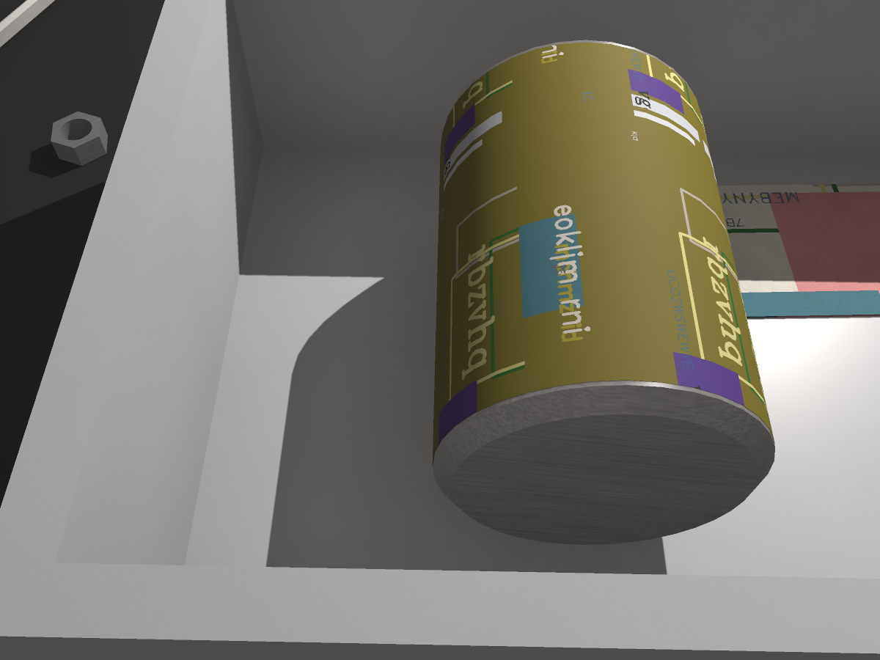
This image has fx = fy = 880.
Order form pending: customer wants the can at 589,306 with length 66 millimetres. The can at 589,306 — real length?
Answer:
Around 125 millimetres.
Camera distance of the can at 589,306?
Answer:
Around 175 millimetres.
